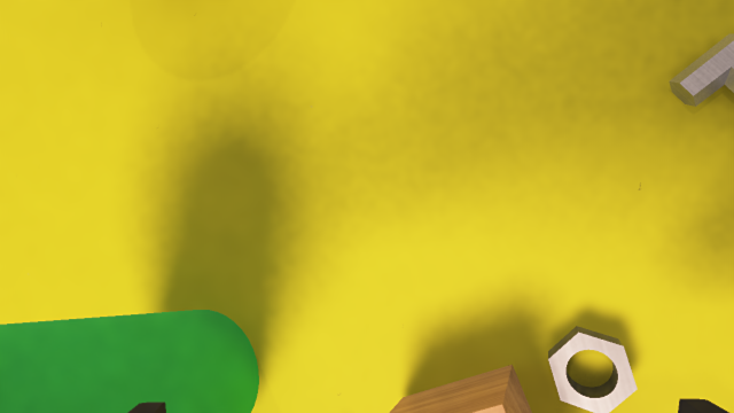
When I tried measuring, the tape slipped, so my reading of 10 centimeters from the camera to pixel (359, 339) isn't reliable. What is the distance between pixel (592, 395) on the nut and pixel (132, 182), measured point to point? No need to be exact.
18 centimeters
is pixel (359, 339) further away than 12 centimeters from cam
yep
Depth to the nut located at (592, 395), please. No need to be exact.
13 centimeters
